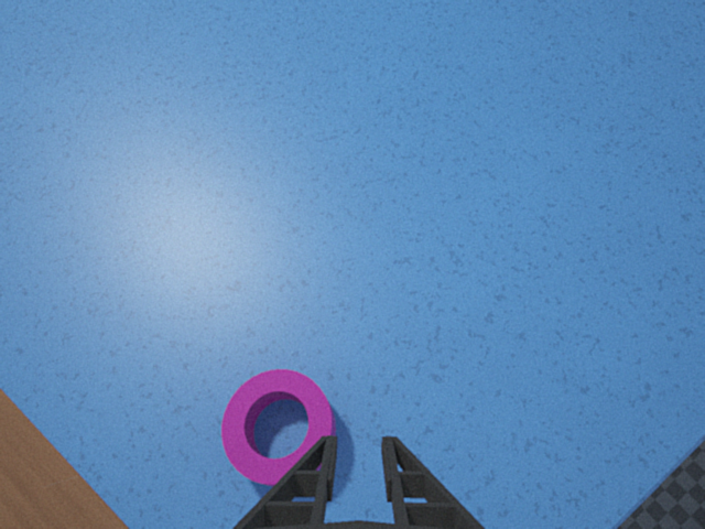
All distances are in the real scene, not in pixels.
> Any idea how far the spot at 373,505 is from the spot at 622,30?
372 mm.
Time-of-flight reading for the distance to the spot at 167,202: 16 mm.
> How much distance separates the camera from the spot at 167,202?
16 mm can't be right. It looks like about 337 mm.
